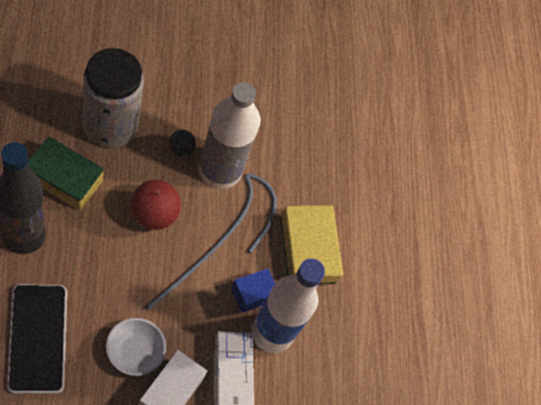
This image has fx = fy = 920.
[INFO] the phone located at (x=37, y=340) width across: 0.07 meters
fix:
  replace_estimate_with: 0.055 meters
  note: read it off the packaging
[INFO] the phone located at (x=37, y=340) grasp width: 0.055 meters
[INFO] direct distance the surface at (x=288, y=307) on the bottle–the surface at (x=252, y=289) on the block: 0.109 meters
